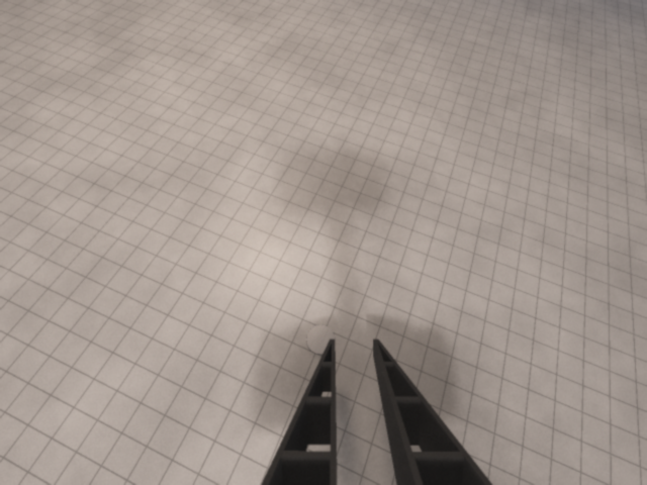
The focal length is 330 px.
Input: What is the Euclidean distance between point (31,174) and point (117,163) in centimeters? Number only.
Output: 6.4
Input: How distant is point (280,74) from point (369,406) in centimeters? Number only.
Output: 31.3
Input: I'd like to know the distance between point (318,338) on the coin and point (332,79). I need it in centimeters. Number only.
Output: 26.3
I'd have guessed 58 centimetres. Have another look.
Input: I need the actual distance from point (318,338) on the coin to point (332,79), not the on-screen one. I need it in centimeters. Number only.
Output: 26.3
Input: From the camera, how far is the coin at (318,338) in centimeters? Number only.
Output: 20.9
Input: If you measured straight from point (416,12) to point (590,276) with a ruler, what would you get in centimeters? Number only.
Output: 36.1
